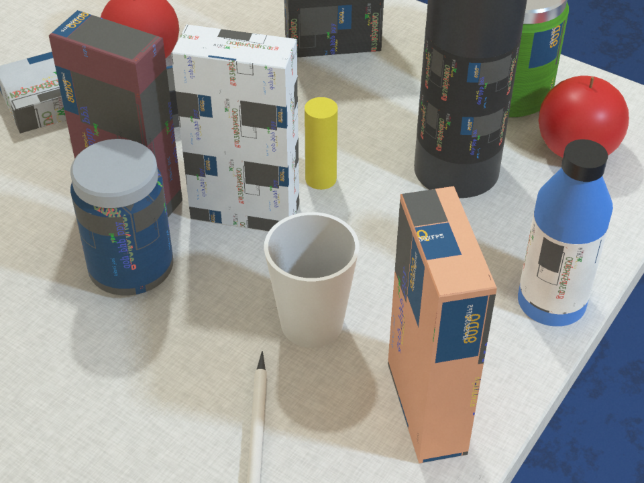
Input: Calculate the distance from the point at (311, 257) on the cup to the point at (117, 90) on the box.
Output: 195 millimeters
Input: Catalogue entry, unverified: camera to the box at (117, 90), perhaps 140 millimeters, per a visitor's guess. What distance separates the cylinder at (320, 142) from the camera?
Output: 941 millimeters
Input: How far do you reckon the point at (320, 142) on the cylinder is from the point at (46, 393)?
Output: 303 millimeters
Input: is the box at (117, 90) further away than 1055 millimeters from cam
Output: no
